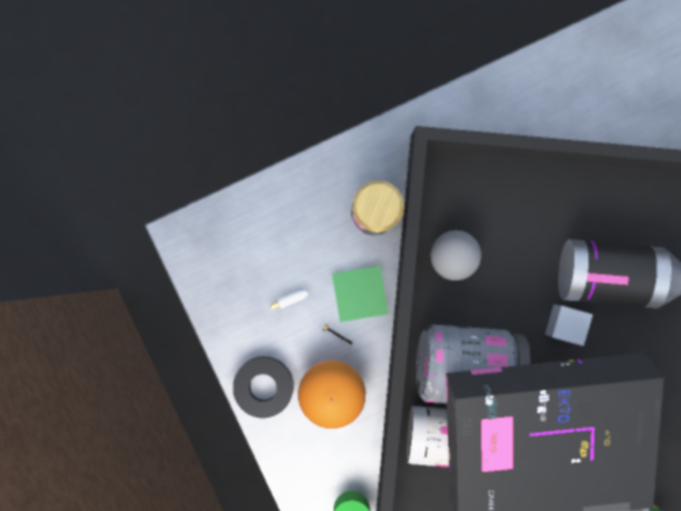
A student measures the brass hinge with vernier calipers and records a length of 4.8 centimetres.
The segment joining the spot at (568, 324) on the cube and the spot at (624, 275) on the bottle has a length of 8.3 centimetres.
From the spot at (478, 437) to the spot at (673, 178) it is 39.9 centimetres.
